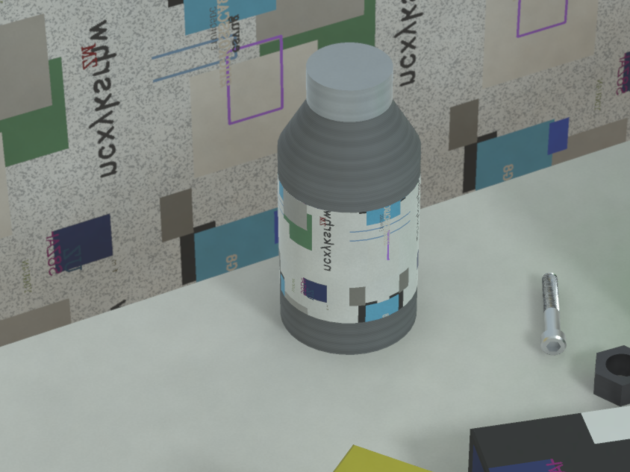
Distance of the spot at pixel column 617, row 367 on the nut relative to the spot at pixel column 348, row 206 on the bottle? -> The distance is about 0.116 meters.
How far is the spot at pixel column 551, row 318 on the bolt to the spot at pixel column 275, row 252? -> roughly 0.48 meters
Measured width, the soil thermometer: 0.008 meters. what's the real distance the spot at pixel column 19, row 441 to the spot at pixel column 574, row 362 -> Around 0.201 meters.
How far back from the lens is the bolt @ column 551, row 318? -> Around 0.865 meters.
